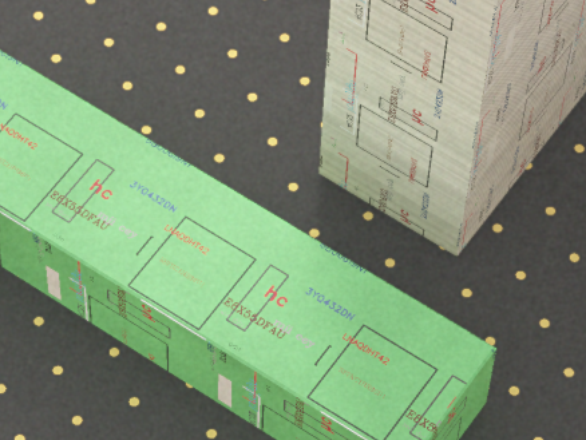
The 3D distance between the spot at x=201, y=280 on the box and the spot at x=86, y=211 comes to 43 millimetres.
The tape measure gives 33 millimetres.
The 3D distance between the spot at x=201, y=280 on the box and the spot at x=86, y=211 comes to 33 millimetres.
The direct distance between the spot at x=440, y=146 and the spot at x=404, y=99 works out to 15 millimetres.
